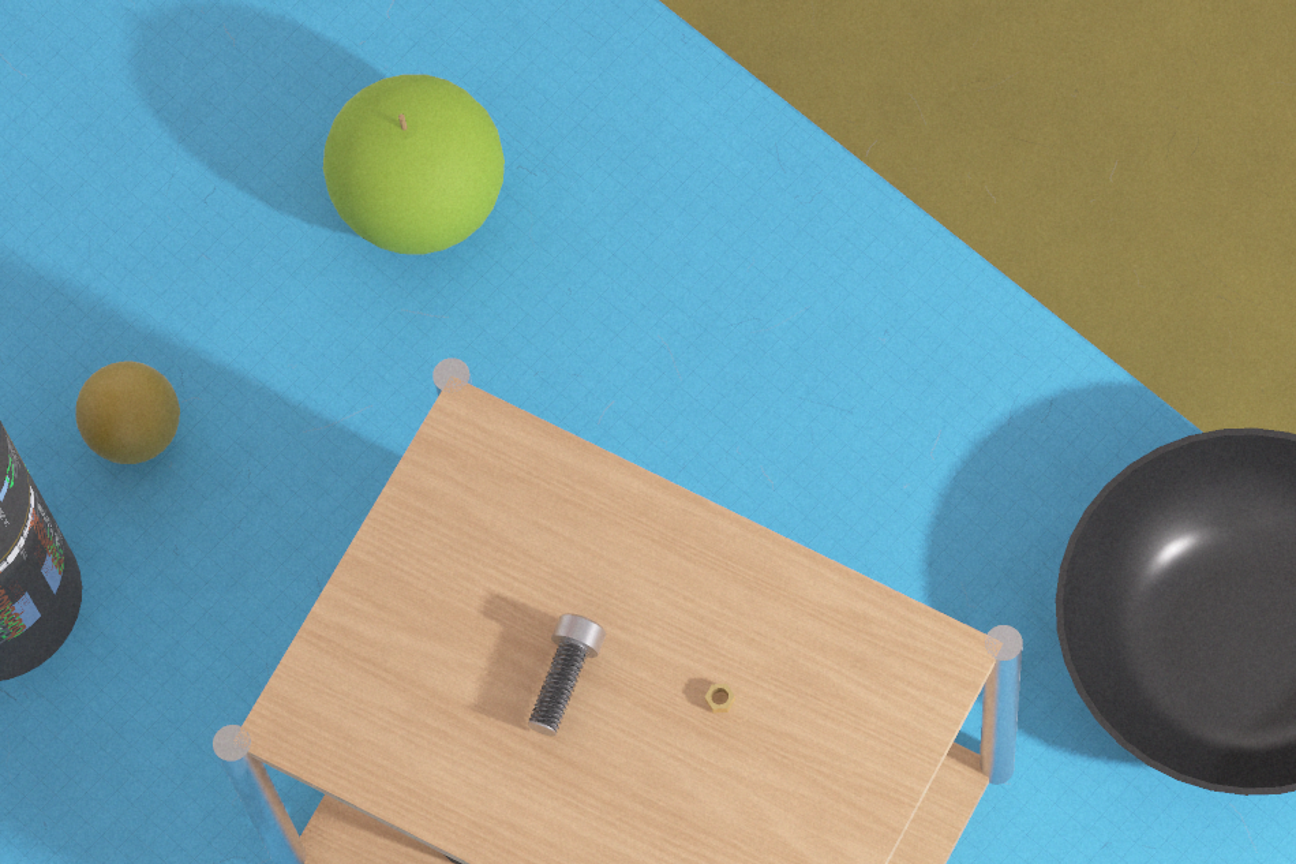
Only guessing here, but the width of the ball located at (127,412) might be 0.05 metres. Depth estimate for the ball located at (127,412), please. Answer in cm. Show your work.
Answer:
Actual span ≈ 4.2 cm
Opposite edges: (75, 412), (179, 412)
Span in pixels = 179 - 75 = 104 px
Focal length ≈ 4210 px
Distance from the camera = focal length · actual span / span in pixels = 4210 · 4.2 / 104 = 170.0 cm
